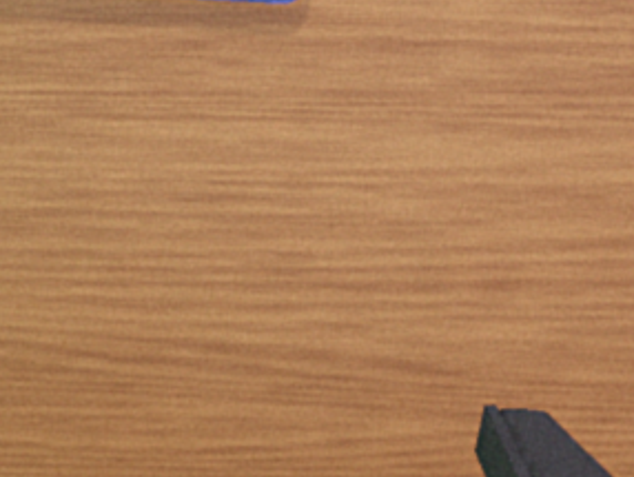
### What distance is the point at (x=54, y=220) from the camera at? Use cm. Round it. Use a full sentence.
The distance between the lens and the point at (x=54, y=220) is 41 cm.

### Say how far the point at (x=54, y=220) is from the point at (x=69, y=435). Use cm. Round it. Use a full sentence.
Going straight from the point at (x=54, y=220) to the point at (x=69, y=435) covers 13 cm.

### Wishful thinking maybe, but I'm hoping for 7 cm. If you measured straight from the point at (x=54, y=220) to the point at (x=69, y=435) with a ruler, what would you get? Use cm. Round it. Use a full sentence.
Between the point at (x=54, y=220) and the point at (x=69, y=435), the distance is 13 cm.

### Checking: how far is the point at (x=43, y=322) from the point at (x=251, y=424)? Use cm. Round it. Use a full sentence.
The point at (x=43, y=322) and the point at (x=251, y=424) are 13 cm apart.

